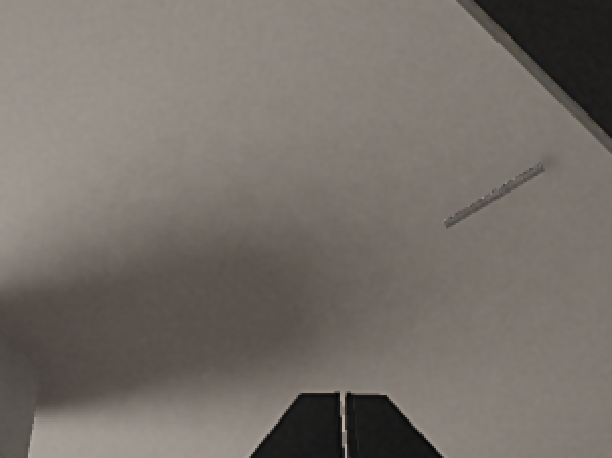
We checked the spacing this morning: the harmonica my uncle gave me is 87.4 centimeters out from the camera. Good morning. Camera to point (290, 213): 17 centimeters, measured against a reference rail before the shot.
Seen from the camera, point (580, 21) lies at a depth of 94.5 centimeters.
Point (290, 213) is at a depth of 17 centimeters.
